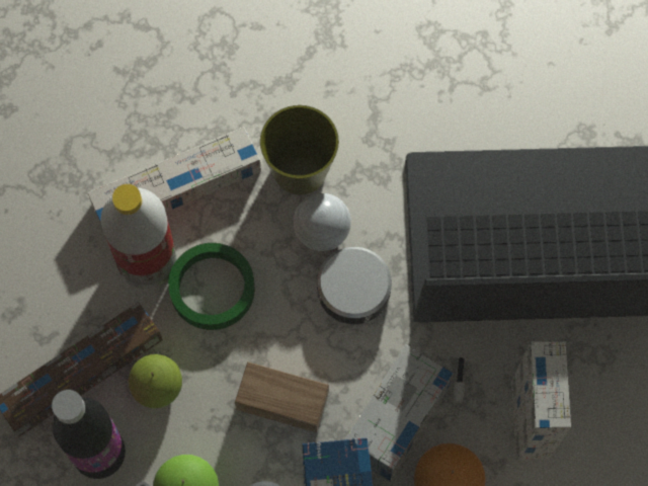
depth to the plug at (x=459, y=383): 5.8 feet
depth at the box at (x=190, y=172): 5.9 feet
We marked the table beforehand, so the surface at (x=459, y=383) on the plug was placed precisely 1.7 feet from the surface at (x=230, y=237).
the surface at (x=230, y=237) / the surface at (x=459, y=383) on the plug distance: 1.7 feet
